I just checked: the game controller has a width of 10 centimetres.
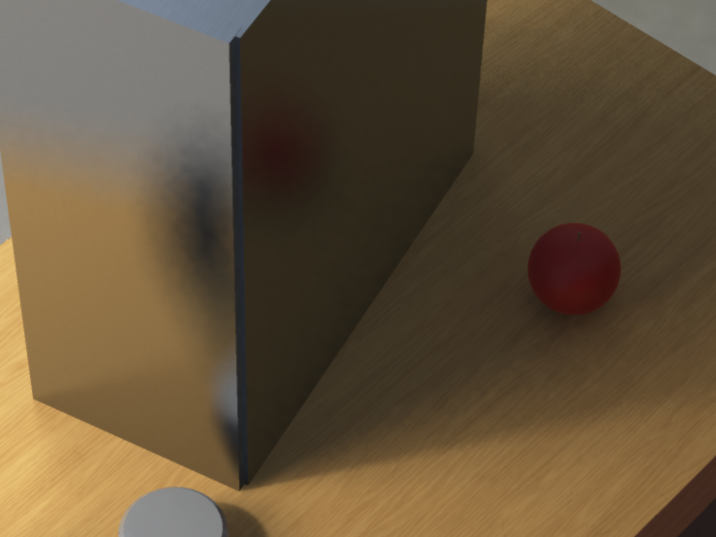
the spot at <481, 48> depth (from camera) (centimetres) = 204
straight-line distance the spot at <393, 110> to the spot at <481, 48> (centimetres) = 19
